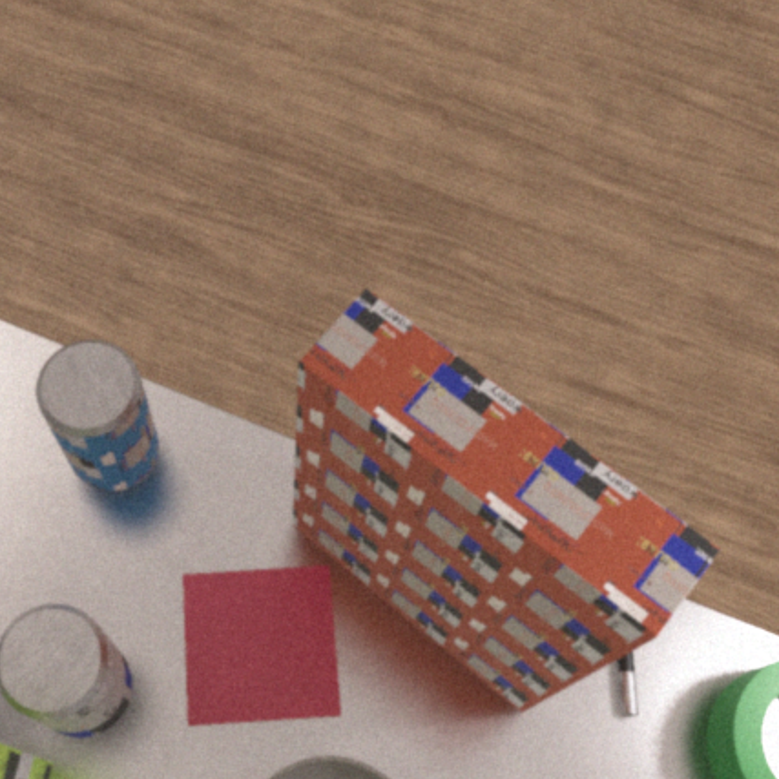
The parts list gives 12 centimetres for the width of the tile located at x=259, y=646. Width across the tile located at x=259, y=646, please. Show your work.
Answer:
Actual span = 12.0 cm (as stated)
No estimate is needed, so the answer is 12.0 cm.
